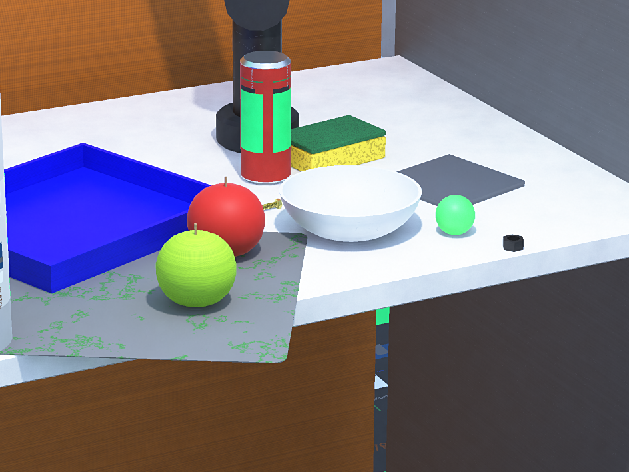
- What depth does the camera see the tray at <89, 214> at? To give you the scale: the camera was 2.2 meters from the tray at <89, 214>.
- Using the given value, 2.2 meters.
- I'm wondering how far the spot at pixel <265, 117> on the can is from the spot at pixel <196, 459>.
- Straight line: 0.7 meters.
